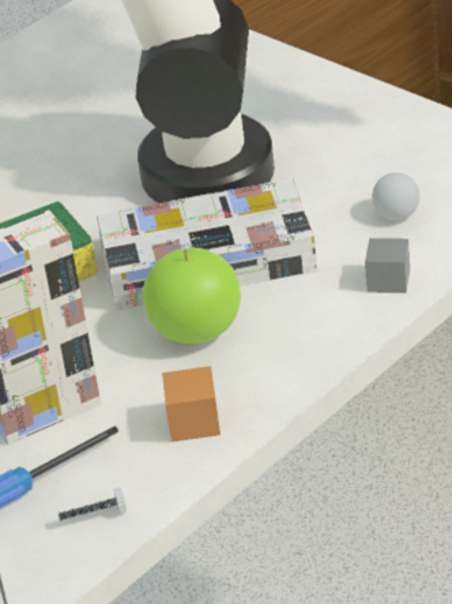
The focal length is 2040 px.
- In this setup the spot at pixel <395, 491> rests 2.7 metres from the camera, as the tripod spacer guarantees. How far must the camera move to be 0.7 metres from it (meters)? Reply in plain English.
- Going by the figure you gave, it's 2 metres.
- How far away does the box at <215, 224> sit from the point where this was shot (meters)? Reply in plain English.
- 1.79 metres from the camera.
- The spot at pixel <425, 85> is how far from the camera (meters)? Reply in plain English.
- The depth is 3.01 metres.
